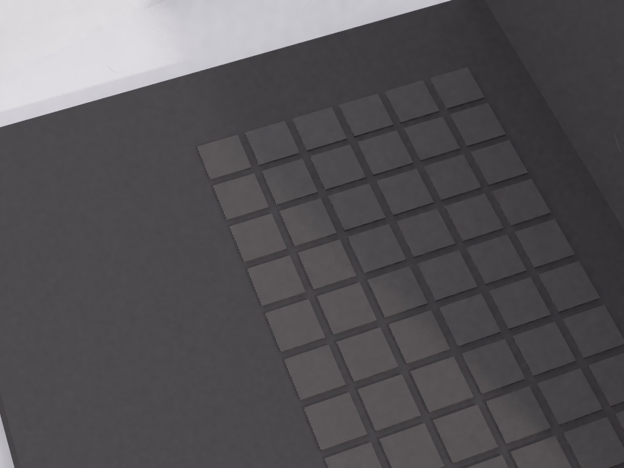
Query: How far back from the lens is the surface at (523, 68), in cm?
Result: 49.1
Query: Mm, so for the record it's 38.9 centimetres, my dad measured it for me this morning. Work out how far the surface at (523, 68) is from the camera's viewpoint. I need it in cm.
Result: 38.9
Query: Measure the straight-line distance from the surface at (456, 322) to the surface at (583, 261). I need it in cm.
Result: 4.2
